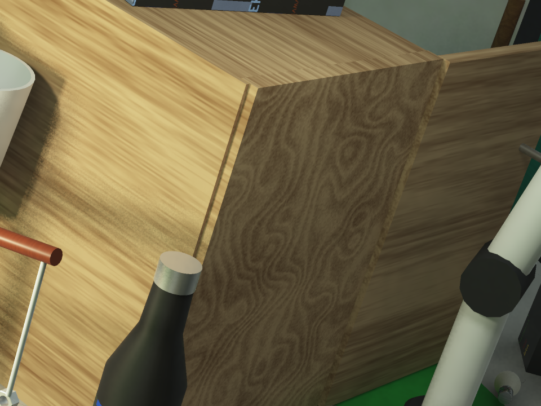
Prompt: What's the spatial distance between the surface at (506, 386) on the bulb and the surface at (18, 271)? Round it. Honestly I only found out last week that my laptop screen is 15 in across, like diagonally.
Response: ~20 in.

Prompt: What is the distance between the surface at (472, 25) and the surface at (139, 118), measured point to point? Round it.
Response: ~66 in.

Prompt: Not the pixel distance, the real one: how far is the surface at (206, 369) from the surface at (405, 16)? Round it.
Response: ~64 in.

